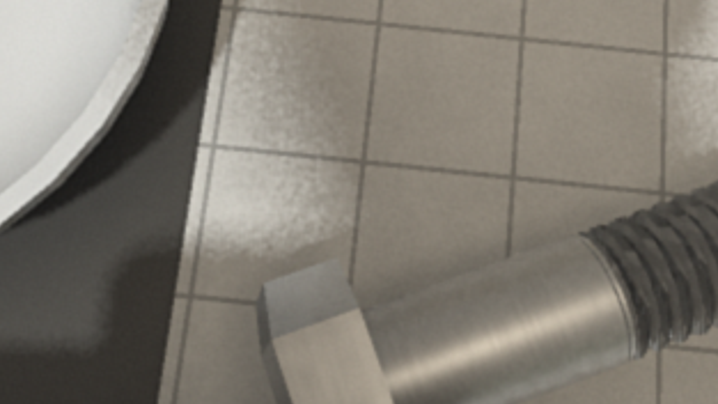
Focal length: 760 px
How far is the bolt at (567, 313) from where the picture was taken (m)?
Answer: approx. 0.096 metres
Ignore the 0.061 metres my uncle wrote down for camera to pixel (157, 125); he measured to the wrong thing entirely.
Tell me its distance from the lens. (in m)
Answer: approx. 0.129 metres
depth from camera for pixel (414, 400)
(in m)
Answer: approx. 0.095 metres
